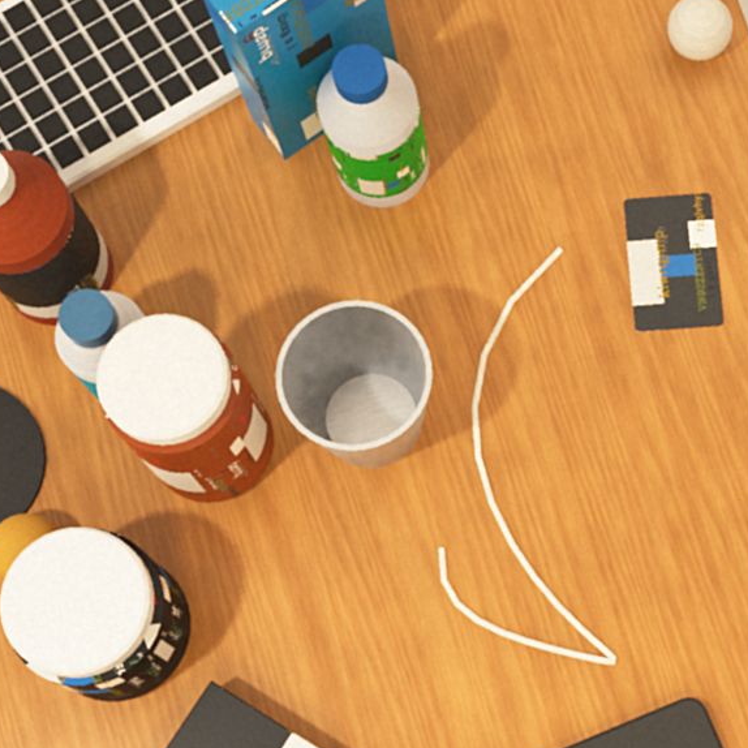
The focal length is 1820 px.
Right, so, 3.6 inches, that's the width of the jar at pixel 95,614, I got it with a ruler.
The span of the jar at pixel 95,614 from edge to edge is 3.6 inches.
